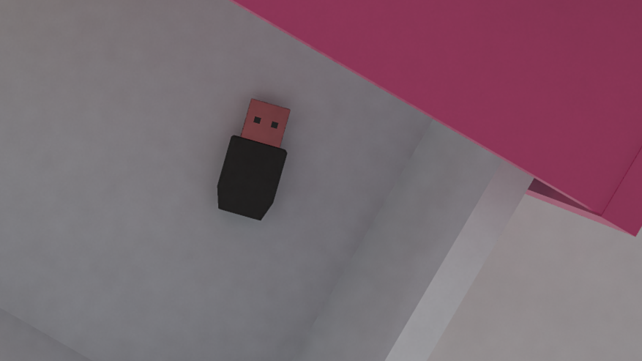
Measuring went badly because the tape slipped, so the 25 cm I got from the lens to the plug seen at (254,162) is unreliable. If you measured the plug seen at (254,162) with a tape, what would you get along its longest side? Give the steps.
Depth ≈ 38.5 cm
Edges: (239, 214), (270, 104)
Size in pixels = √((270 - 239)² + (214 - 104)²) = 114 px
Focal length ≈ 1310 px
Physical size = depth × size in pixels / focal length = 38.5 × 114 / 1310 = 3.4 cm
